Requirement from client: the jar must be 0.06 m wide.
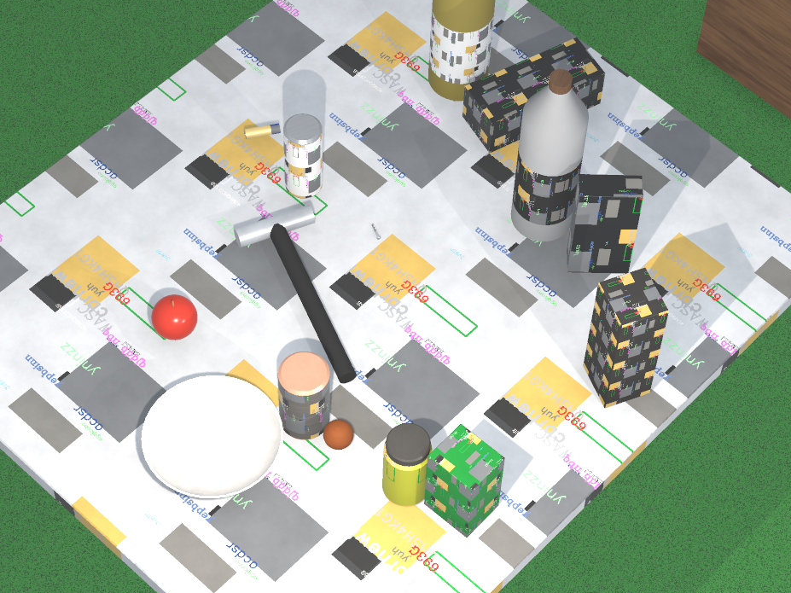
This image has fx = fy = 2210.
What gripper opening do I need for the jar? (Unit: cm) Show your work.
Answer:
Depth ≈ 276.7 cm
Endpoints: (383, 461), (425, 467)
Span in pixels = √((425 - 383)² + (467 - 461)²) = 42 px
Actual span = depth × span in pixels / focal length = 276.7 × 42 / 2210 = 5.3 cm
